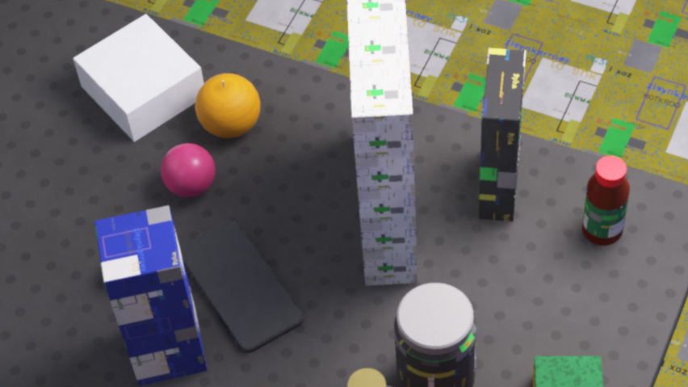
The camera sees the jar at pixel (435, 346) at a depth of 1.45 meters.
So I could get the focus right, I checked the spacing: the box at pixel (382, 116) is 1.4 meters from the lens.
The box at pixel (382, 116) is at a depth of 1.4 meters.
